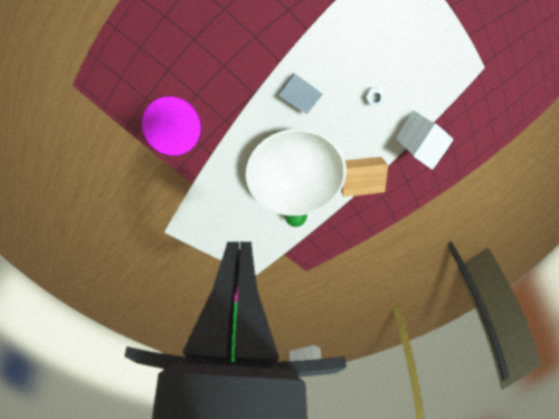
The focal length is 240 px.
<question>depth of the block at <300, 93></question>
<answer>277 mm</answer>
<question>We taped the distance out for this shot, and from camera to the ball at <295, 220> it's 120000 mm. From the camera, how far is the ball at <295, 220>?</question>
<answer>That 120000 mm doesn't fit this picture. I'd estimate 389 mm.</answer>
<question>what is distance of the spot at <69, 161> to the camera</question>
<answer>1058 mm</answer>
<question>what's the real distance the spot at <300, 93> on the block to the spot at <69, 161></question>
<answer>1573 mm</answer>
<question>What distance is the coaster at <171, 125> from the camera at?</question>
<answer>310 mm</answer>
